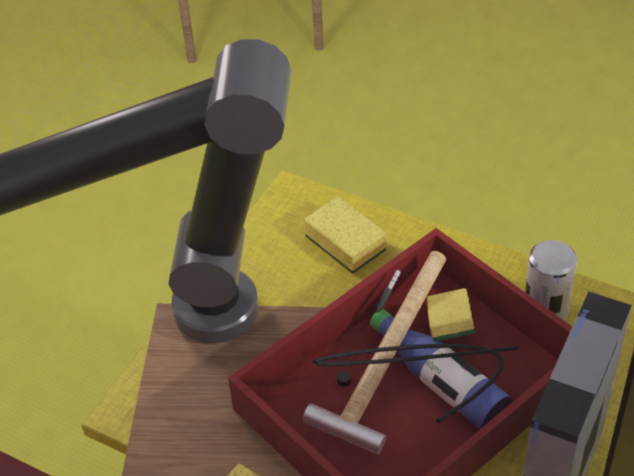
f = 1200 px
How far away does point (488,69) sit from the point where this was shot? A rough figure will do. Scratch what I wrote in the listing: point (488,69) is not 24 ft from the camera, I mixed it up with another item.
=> about 11 ft
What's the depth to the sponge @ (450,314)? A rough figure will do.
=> about 5 ft
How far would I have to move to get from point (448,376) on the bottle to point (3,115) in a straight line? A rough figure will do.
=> about 7 ft
